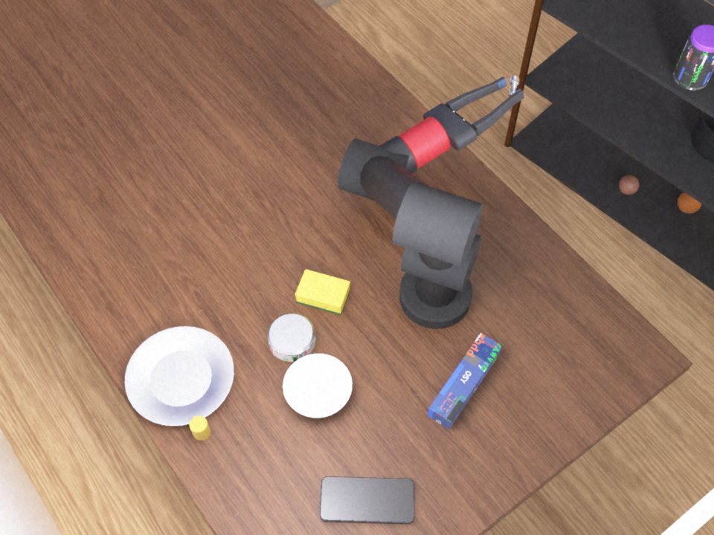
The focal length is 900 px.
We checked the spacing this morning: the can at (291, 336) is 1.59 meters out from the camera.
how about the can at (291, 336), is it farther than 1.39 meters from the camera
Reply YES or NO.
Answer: YES
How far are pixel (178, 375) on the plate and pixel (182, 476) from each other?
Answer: 0.18 meters
